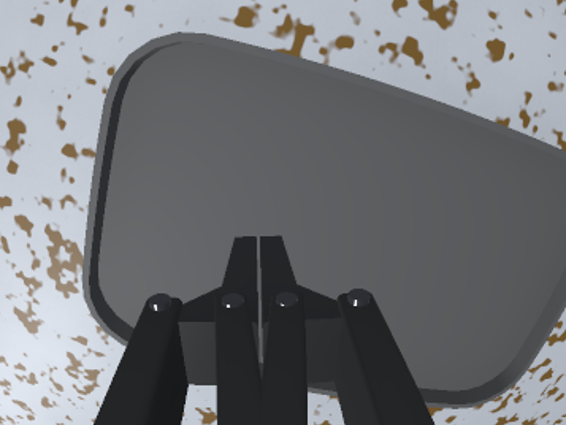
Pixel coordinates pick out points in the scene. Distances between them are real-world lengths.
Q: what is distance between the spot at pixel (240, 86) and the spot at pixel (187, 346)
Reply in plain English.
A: It's about 9.3 centimeters.
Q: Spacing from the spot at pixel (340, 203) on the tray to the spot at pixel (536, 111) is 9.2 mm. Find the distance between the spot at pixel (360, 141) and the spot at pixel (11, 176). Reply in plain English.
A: I'd say 14.6 centimeters.
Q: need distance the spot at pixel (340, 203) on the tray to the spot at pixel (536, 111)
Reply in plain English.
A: That 9.2 mm doesn't fit this picture. I'd estimate 9.2 centimeters.
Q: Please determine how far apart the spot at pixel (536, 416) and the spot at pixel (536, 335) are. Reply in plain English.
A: I get 8.7 centimeters.
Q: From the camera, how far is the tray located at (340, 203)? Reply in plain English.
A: 15.9 centimeters, roughly.
